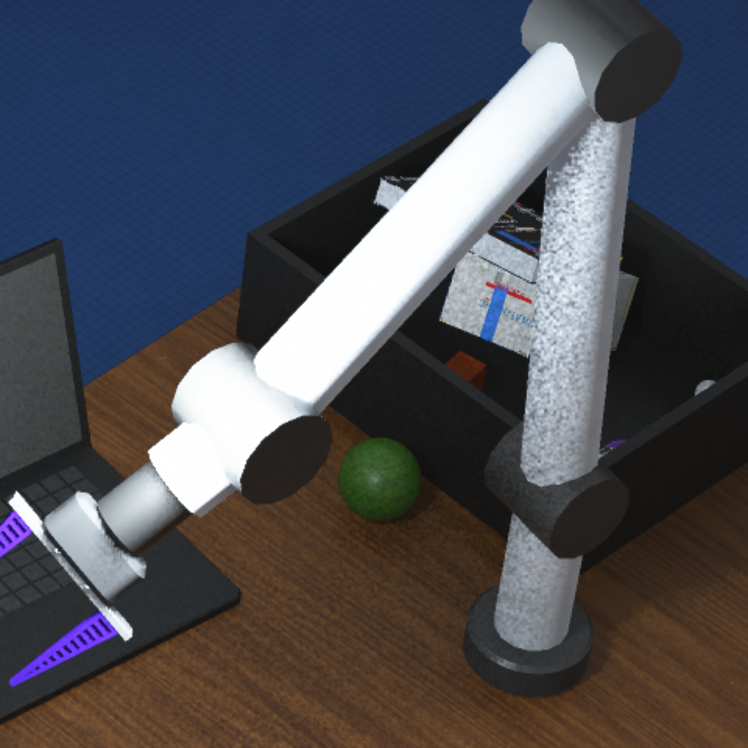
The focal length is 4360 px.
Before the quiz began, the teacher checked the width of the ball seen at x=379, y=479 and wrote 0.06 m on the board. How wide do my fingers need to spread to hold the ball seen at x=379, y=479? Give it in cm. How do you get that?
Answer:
Real size ≈ 6.0 cm (from the question)
So the width is 6.0 cm.
